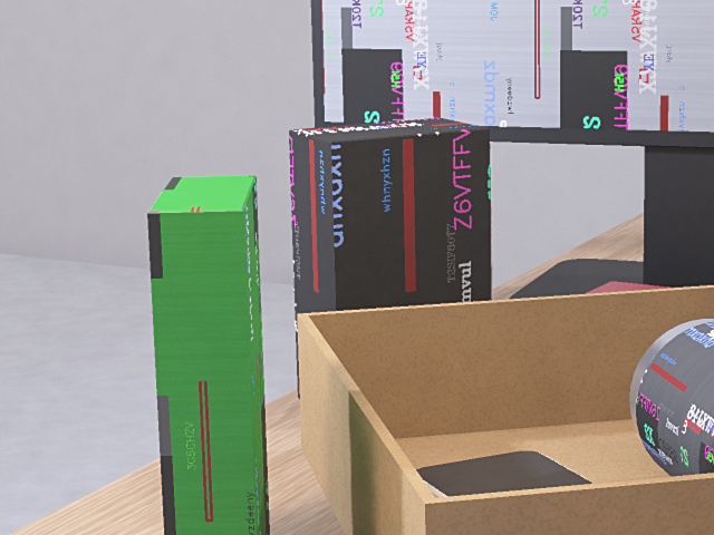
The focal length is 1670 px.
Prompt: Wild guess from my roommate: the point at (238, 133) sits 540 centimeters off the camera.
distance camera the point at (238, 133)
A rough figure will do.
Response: 436 centimeters

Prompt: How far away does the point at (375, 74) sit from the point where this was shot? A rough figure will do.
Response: 127 centimeters

